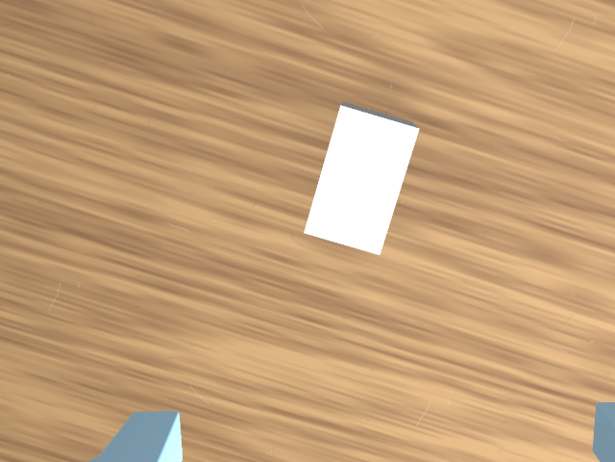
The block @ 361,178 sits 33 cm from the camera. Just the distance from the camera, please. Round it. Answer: 33 cm
